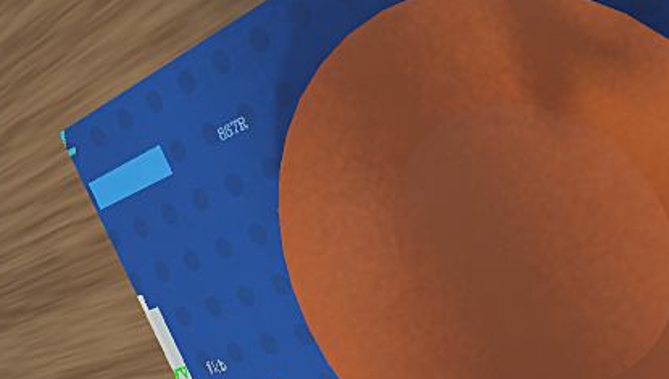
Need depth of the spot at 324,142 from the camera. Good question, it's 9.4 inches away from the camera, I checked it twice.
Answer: 9.4 inches.
